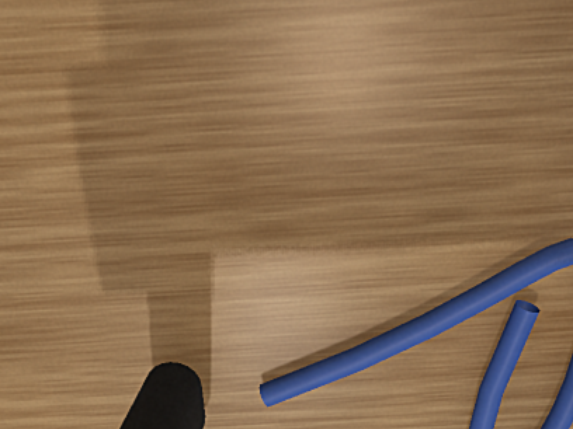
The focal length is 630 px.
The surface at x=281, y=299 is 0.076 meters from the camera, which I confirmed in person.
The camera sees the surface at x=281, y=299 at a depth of 0.076 meters.
